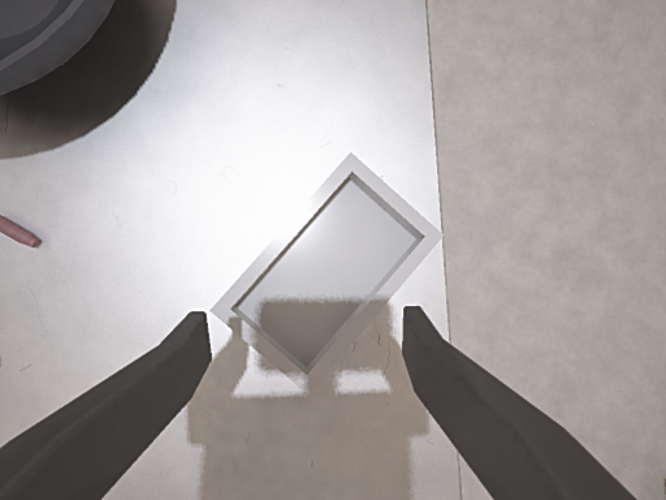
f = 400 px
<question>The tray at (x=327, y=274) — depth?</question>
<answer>21.4 centimetres</answer>
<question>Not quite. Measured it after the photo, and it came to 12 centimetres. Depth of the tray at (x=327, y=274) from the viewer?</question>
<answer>12 centimetres</answer>
